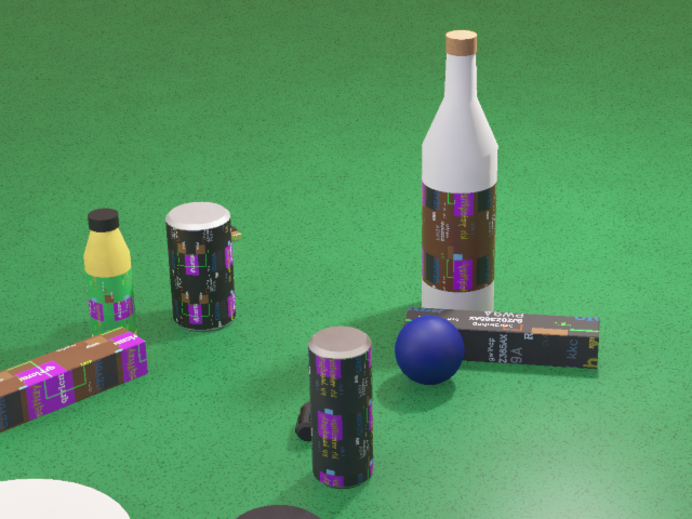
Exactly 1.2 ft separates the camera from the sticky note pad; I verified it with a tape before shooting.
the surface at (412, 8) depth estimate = 9 ft
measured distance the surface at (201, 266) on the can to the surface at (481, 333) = 1 ft
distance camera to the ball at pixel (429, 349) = 5 ft
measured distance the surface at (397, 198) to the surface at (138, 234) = 1 ft
